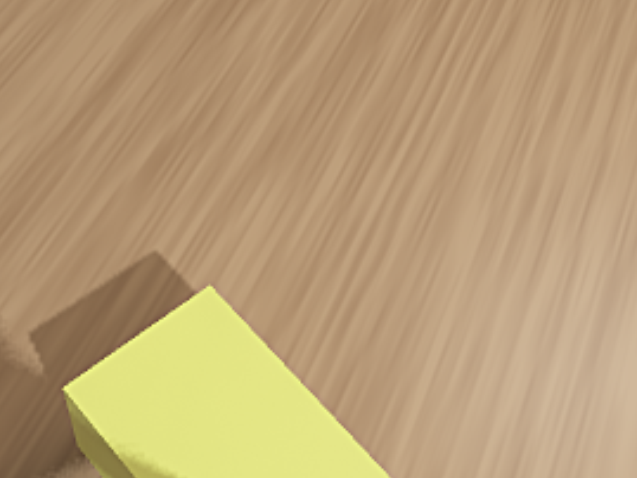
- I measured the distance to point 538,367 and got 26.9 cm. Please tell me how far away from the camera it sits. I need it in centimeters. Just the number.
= 26.9
